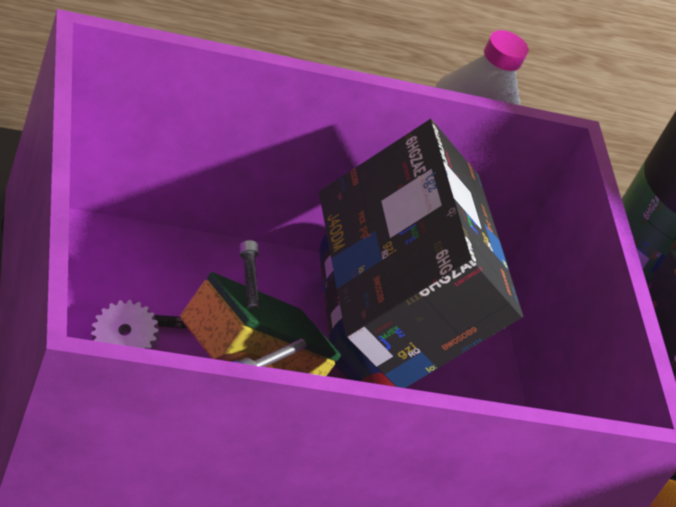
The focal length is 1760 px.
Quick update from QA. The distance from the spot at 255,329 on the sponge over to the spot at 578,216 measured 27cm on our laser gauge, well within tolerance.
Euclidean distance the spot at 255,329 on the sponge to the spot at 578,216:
27cm
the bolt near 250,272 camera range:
117.9cm
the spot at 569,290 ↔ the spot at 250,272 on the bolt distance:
24.7cm
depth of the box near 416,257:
113.5cm
